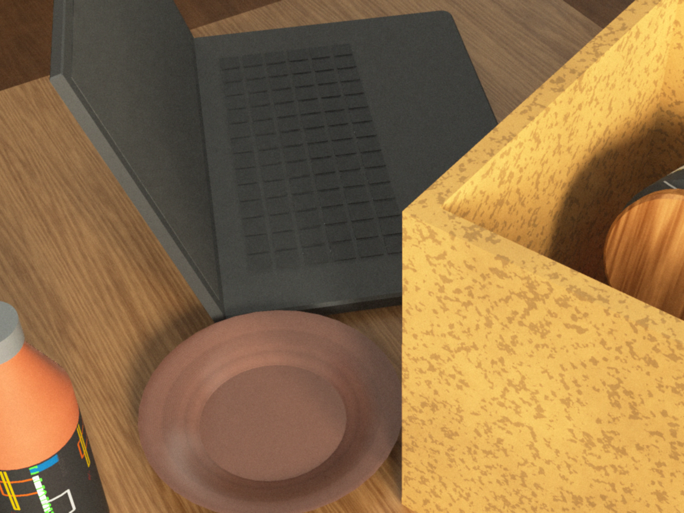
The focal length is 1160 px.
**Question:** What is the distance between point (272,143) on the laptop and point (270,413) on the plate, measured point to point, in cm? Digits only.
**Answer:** 25.7

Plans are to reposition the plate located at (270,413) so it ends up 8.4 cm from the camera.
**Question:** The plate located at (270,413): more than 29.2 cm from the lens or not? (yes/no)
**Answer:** yes

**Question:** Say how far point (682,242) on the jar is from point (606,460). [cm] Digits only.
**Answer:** 12.1

